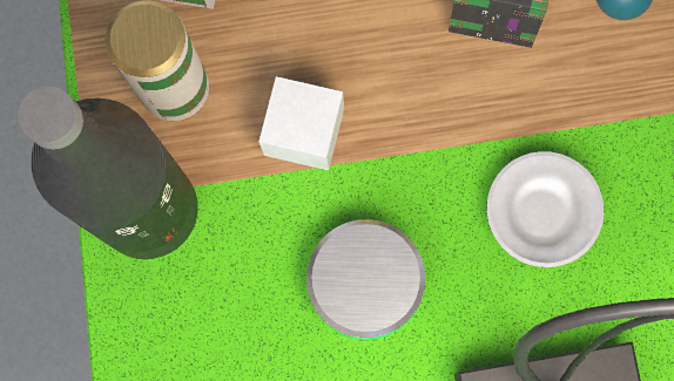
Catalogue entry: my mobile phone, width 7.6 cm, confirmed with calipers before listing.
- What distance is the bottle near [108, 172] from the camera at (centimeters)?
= 75.4
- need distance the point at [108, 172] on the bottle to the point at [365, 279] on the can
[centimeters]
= 24.1
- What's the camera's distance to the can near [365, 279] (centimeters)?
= 92.6
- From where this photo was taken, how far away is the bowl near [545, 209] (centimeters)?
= 96.3
